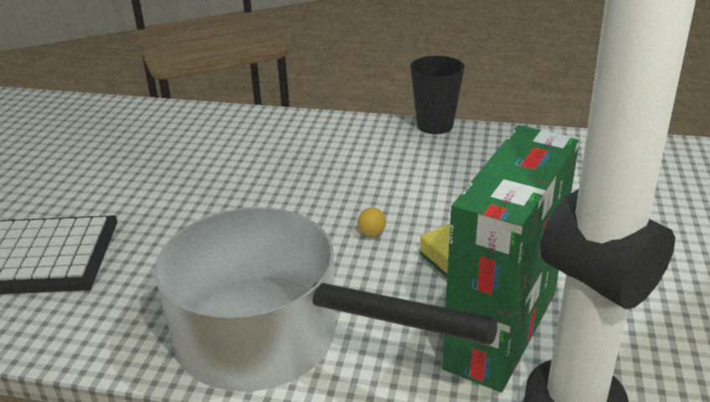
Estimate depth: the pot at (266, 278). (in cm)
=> 83cm
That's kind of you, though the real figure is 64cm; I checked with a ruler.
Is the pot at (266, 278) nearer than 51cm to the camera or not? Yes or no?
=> no
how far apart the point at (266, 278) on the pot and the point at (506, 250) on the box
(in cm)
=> 25cm
